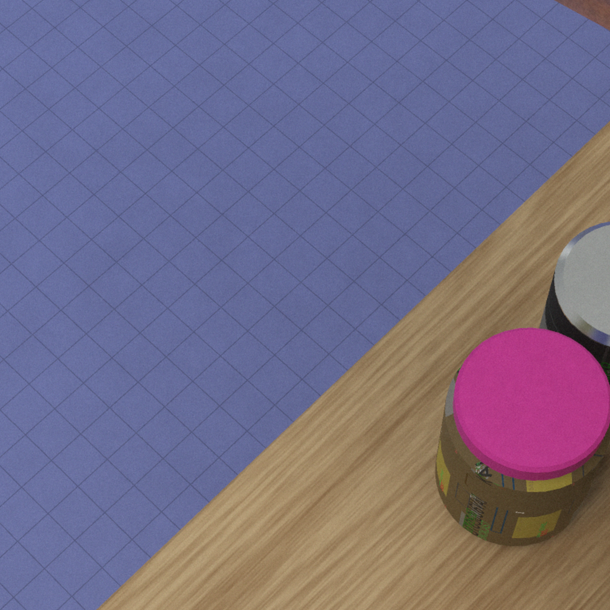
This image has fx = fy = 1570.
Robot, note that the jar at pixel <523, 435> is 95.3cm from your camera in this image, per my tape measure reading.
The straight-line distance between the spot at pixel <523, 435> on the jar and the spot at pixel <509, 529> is 10.3cm.
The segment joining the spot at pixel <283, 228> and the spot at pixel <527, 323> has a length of 111.8cm.
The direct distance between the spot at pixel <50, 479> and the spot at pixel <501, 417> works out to 121.4cm.
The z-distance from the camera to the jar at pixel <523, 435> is 95.3cm.
